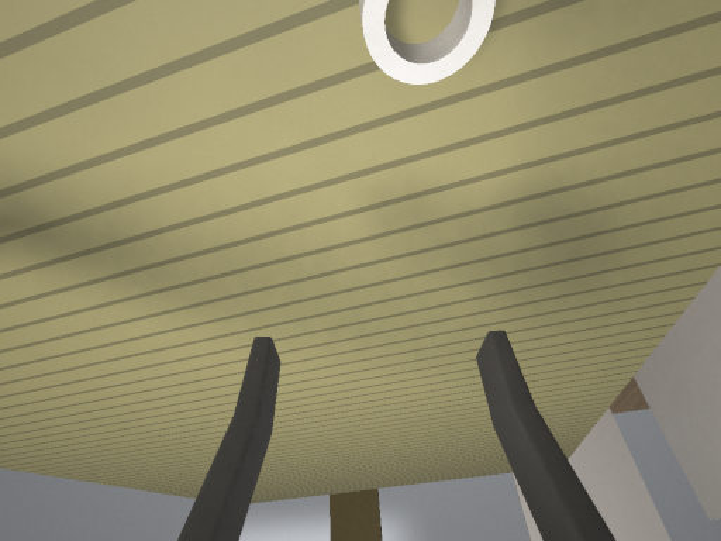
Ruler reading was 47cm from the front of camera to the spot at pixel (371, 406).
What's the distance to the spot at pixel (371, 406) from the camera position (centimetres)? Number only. 47
